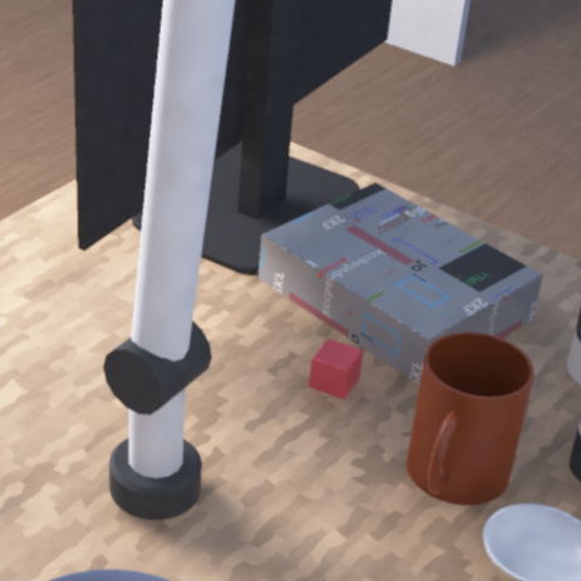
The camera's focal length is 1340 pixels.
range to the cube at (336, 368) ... 117.3 centimeters
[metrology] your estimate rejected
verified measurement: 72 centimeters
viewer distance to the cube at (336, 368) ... 72 centimeters
